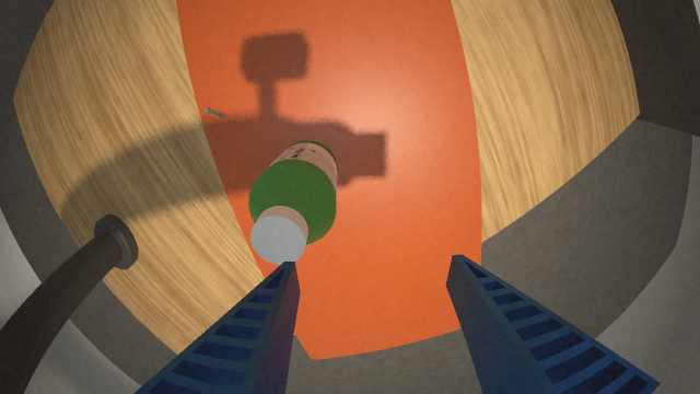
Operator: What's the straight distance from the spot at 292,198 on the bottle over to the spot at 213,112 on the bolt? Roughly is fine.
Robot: 16 centimeters
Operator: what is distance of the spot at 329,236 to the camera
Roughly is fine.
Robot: 29 centimeters
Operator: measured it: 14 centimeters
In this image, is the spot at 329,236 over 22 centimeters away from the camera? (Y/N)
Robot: N
